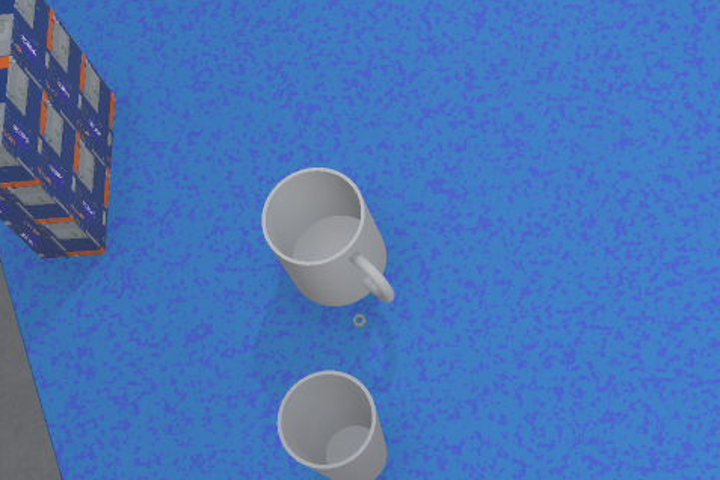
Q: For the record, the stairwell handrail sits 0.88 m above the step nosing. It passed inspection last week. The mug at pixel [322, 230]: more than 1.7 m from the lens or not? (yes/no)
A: No.
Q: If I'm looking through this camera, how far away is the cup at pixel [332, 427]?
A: 1.3 m.
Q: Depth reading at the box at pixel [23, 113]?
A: 1.25 m.
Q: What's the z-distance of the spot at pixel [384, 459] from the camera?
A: 1.29 m.
